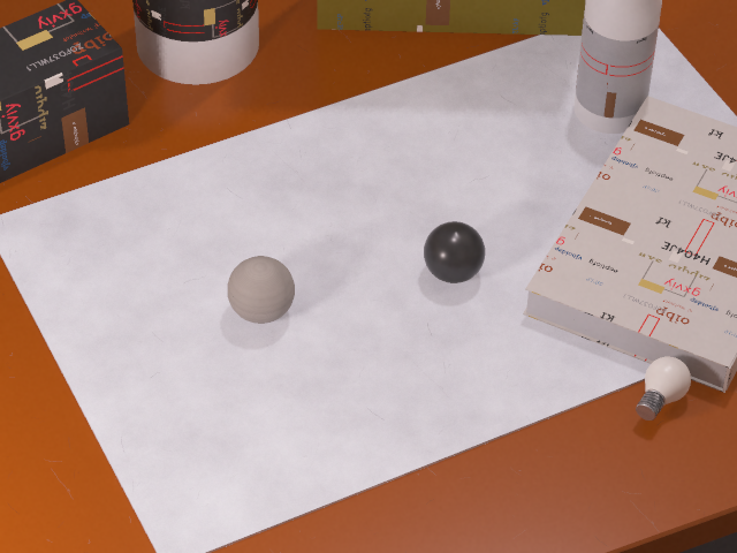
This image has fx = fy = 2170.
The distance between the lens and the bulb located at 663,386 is 1.3 m.
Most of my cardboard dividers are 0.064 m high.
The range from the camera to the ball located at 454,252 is 1.4 m.
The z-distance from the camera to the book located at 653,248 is 1.4 m.
